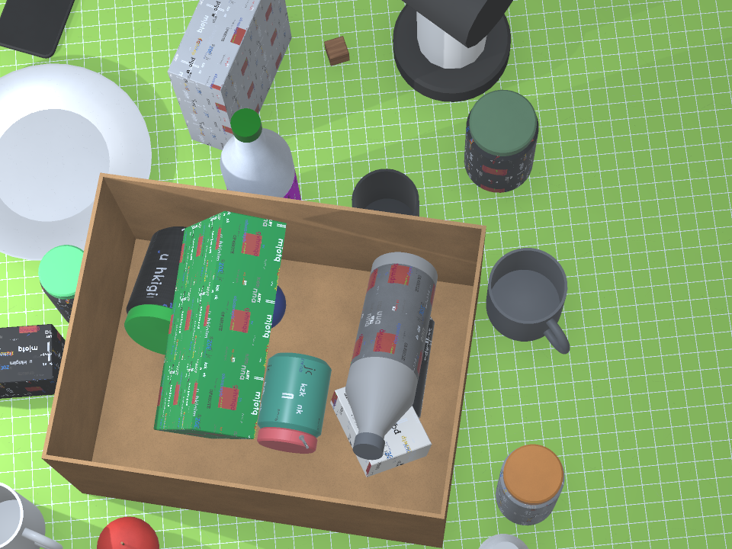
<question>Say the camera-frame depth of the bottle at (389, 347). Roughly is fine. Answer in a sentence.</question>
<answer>The camera is 1.8 m from the bottle at (389, 347).</answer>
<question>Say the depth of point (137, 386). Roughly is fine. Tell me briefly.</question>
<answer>Close to 2 m.</answer>
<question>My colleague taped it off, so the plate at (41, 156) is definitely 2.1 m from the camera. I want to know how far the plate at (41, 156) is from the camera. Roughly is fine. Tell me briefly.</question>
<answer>Depth: 2.1 m.</answer>
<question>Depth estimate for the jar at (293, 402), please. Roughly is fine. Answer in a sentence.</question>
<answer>It's 1.9 m away.</answer>
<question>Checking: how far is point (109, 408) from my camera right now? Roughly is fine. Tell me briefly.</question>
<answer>Depth: 2 m.</answer>
